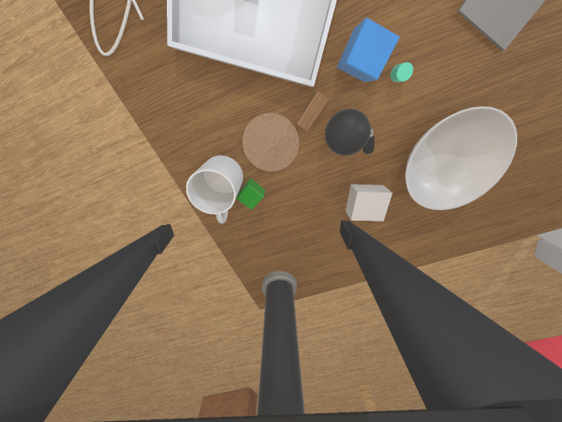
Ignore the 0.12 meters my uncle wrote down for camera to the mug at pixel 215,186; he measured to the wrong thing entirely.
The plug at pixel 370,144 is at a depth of 0.38 meters.
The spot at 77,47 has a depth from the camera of 0.89 meters.
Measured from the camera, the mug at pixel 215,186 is 0.42 meters away.
